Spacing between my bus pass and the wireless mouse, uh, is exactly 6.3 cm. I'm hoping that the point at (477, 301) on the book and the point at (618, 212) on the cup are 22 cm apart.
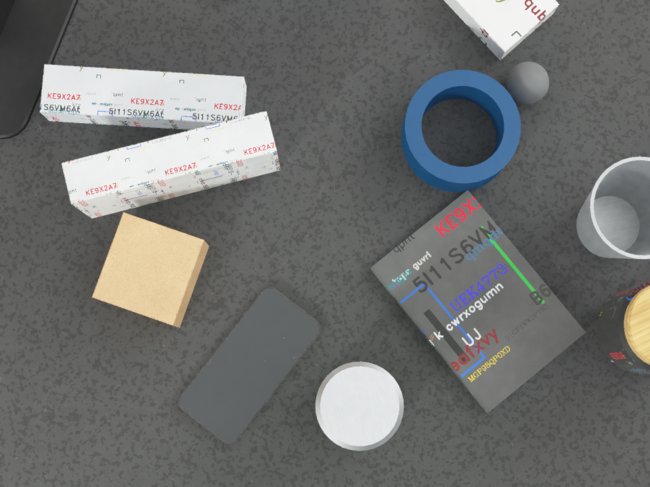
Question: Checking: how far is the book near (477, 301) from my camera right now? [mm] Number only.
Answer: 1047

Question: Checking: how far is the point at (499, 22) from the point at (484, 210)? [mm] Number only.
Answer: 179

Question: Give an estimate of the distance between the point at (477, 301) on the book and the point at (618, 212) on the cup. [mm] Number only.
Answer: 161

